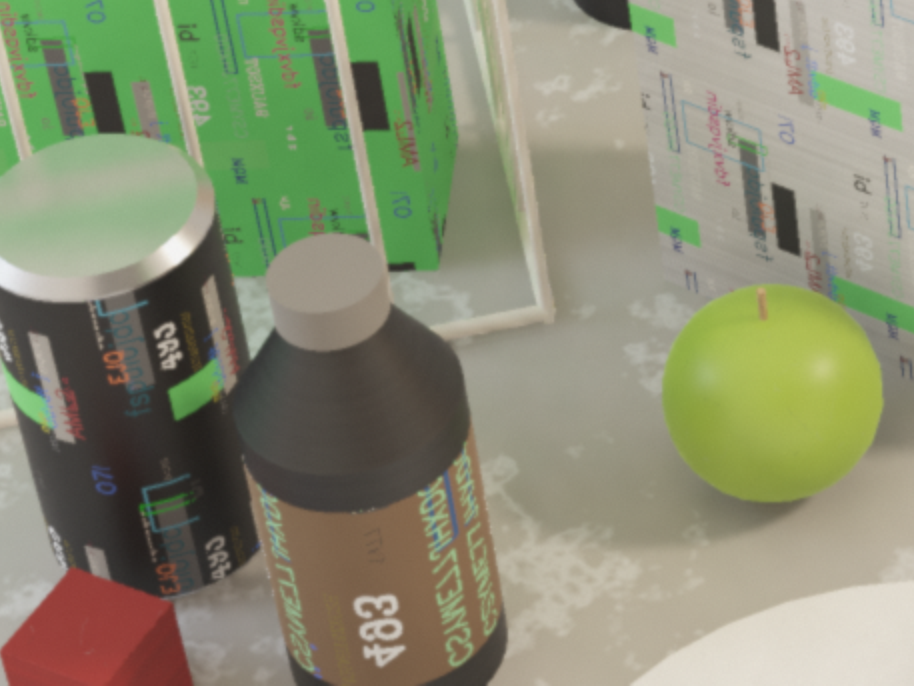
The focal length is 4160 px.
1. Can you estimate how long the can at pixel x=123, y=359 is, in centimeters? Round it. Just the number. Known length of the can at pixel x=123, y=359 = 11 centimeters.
11
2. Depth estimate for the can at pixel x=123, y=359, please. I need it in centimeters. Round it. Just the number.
91
